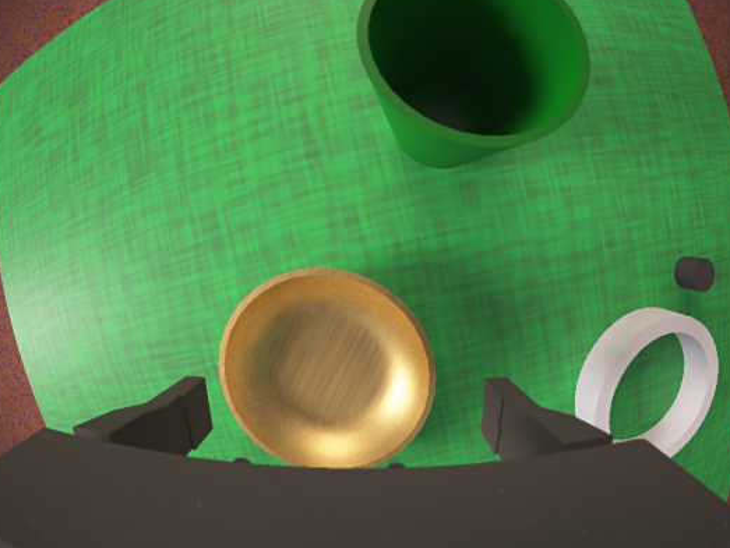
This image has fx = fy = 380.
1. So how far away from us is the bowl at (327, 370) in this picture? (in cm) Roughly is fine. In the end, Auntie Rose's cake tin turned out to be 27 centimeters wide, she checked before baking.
18
